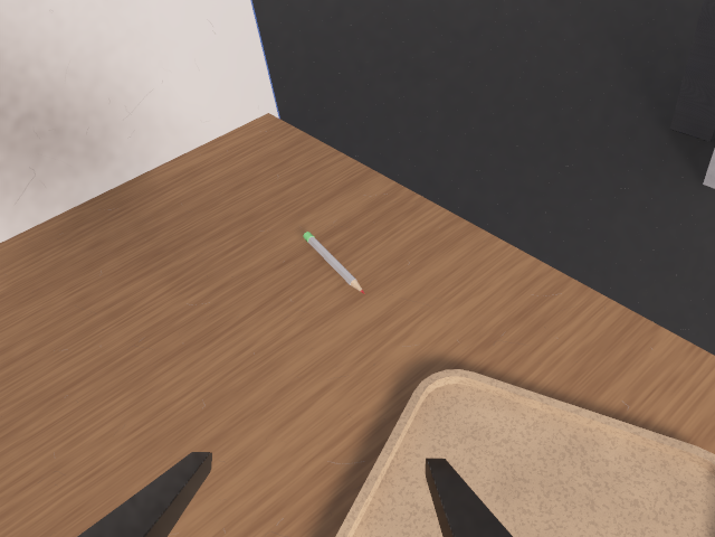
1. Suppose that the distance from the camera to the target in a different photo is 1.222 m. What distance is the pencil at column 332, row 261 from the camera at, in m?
0.479 m
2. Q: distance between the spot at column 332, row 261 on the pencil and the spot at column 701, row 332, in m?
1.087 m
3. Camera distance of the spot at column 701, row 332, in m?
1.247 m
